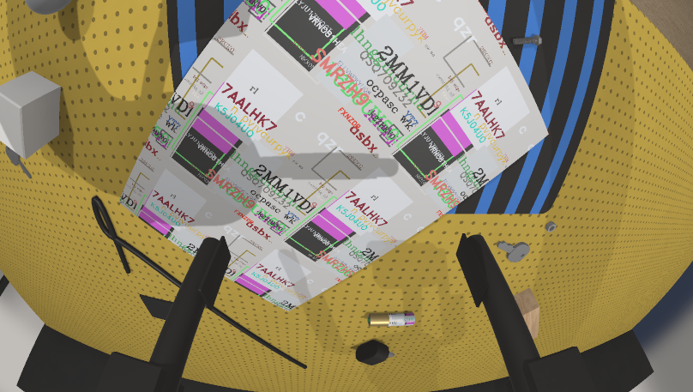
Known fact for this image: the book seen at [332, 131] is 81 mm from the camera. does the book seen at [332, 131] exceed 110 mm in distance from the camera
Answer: No
